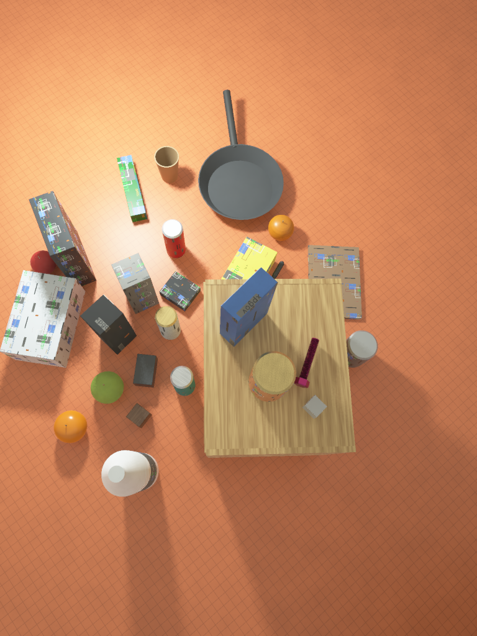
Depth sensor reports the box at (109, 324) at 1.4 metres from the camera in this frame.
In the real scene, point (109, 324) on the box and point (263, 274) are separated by 0.56 metres, point to point.
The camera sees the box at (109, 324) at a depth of 1.4 metres.
